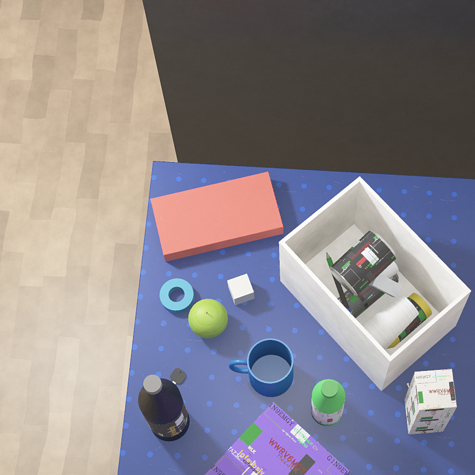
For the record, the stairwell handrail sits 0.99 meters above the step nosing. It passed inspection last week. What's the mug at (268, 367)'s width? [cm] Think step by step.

Depth ≈ 223.0 cm
Edges: (250, 350), (290, 384)
Span in pixels = √((290 − 250)² + (384 − 350)²) = 52 px
Focal length ≈ 1180 px
True span = depth × span in pixels ÷ focal length = 223.0 × 52 ÷ 1180 = 9.8 cm
